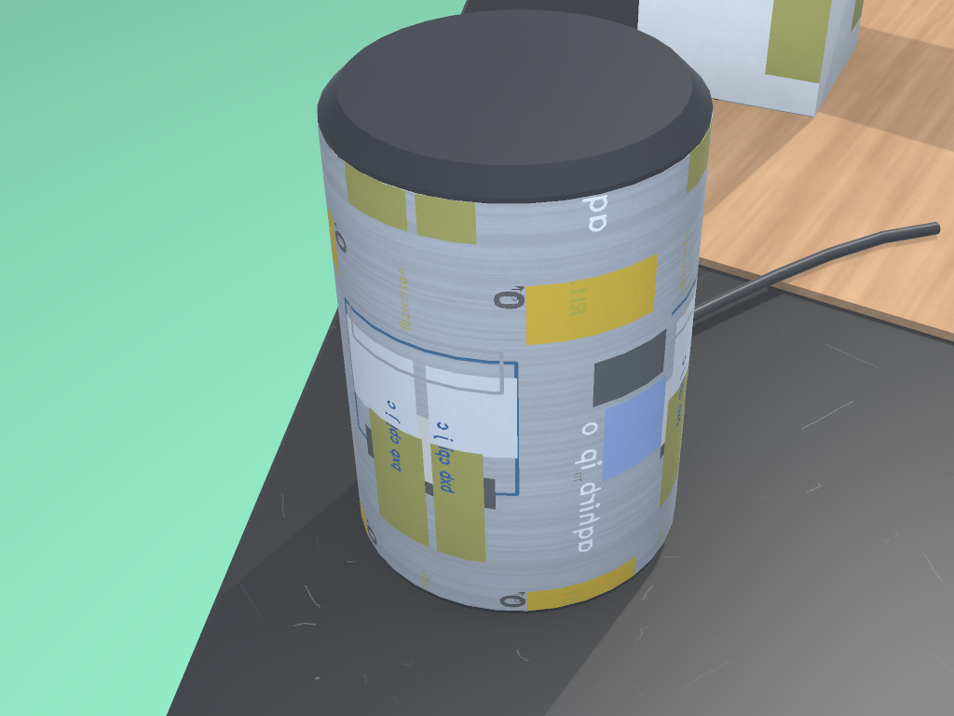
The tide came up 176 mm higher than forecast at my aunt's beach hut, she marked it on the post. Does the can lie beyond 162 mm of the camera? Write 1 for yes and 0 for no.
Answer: 1
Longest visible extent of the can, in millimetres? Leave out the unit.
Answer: 125
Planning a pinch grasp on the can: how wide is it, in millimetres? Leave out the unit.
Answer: 70
